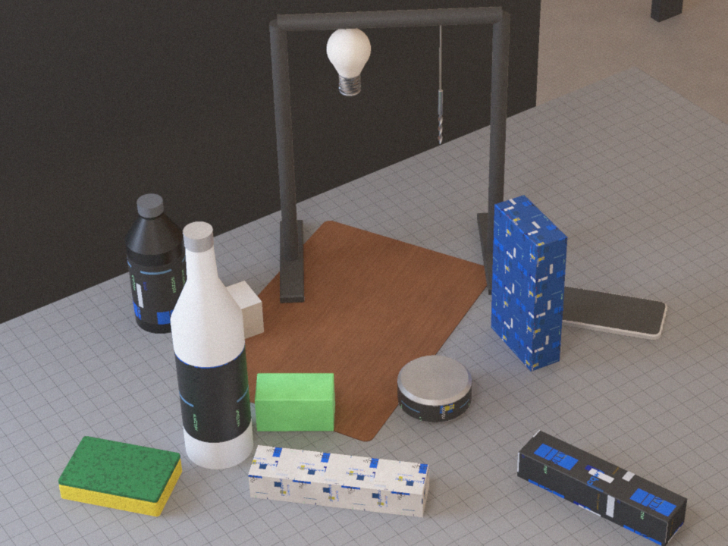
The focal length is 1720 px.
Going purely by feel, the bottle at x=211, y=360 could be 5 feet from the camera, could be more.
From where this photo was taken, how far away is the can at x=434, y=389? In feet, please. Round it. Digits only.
6

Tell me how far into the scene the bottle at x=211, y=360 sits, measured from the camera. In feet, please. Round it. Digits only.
6

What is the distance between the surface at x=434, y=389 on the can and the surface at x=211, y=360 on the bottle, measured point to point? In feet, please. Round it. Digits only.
1

